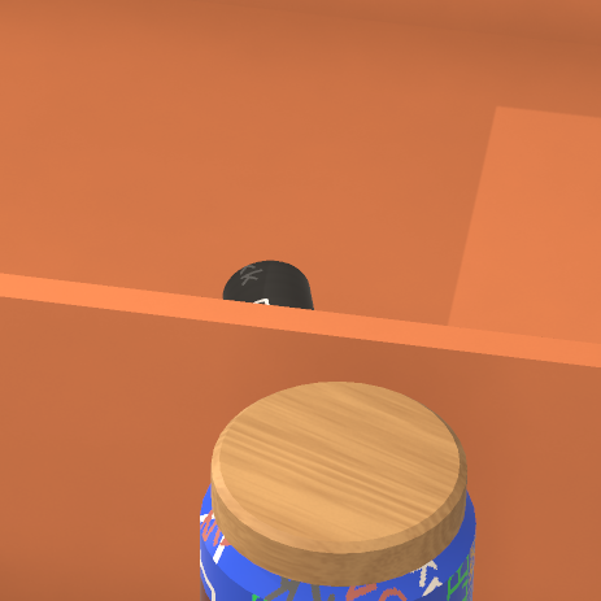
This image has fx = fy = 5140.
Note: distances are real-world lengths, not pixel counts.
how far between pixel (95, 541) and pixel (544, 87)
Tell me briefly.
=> 0.28m or so.
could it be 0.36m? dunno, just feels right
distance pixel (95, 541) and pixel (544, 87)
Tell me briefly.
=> That's roughly 0.28m.
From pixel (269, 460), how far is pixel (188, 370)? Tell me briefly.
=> 0.08m
